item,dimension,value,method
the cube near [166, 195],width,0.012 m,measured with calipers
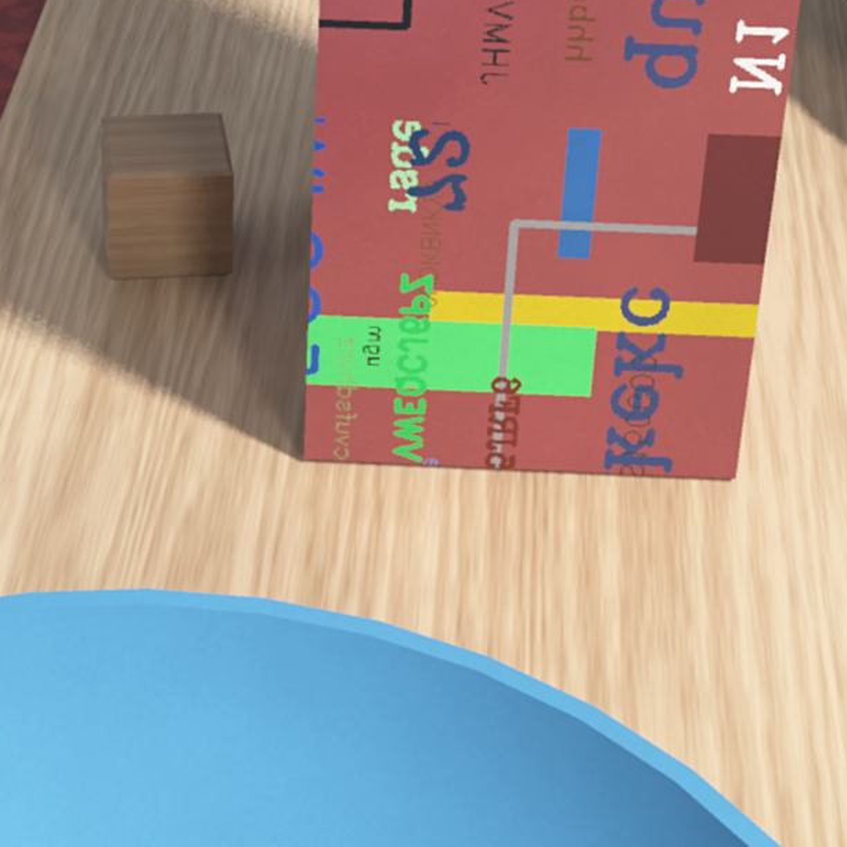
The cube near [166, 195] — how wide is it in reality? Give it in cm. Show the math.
True size ≈ 1.2 cm (your figure)
Answer: 1.2 cm
